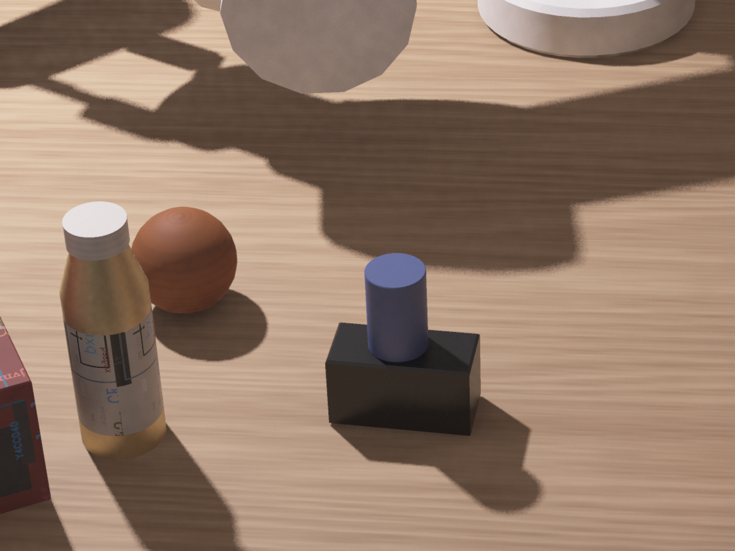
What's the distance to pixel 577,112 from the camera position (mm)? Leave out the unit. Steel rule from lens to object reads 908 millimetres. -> 908
